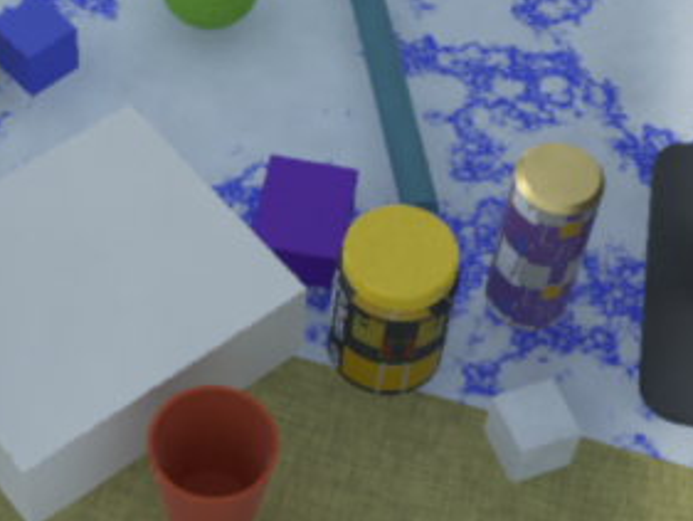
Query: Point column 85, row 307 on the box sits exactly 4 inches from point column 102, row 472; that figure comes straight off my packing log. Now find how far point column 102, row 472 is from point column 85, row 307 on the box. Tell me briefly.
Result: Based on your figure, 4 inches.
